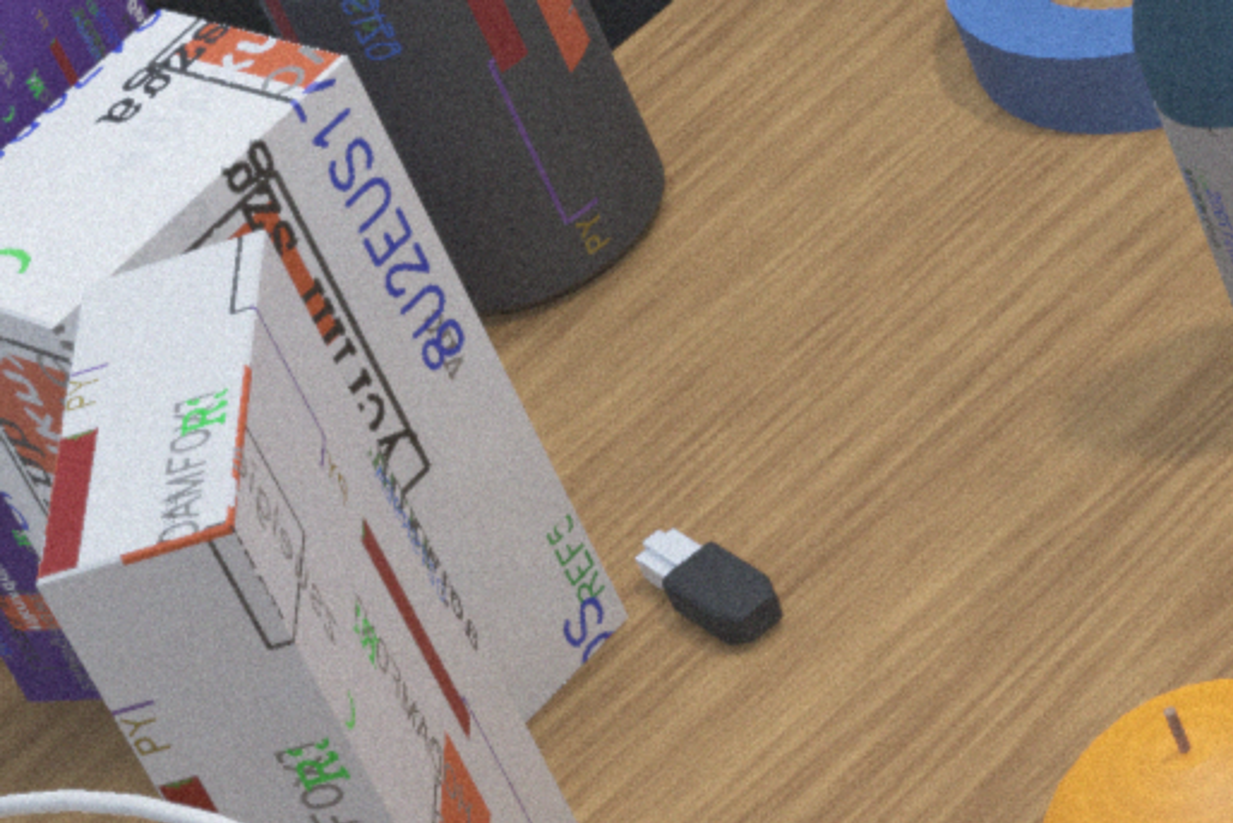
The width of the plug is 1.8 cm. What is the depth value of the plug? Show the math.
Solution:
True size ≈ 1.8 cm (from the question)
Opposite edges: (687, 618), (731, 552)
Apparent size = √((731 − 687)² + (618 − 552)²) = 79 px
Focal length ≈ 5220 px
Distance from the camera = focal length × true size / apparent size = 5220 × 1.8 / 79 = 118.9 cm
